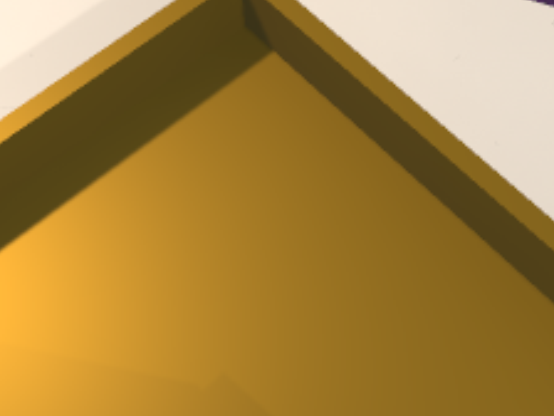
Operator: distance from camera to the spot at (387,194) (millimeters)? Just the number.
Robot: 200
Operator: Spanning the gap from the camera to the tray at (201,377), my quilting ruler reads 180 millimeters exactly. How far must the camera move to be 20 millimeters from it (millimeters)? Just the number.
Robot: 160
